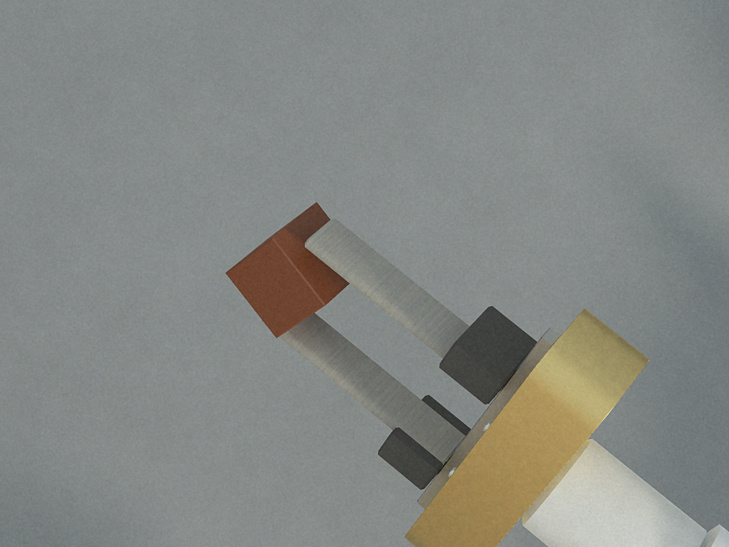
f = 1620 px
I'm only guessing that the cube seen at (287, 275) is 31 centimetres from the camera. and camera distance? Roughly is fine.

69 centimetres

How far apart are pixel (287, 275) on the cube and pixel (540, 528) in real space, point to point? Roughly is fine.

15 centimetres

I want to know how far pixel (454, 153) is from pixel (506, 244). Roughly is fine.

7 centimetres

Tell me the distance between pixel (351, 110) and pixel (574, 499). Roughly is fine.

50 centimetres

